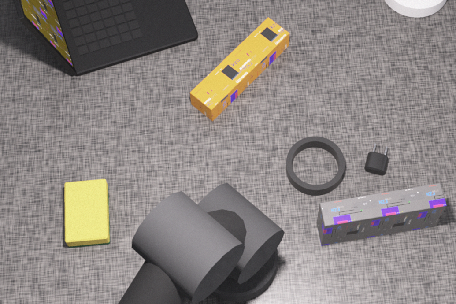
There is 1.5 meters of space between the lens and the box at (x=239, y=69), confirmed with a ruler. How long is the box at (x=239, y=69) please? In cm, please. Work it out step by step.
Distance ≈ 150.0 cm, as given
Edge pixels: (198, 109), (281, 27)
Apparent span = √((281 − 198)² + (109 − 27)²) = 117 px
Focal length ≈ 930 px
True span = distance × apparent span ÷ focal length = 150.0 × 117 ÷ 930 = 18.9 cm
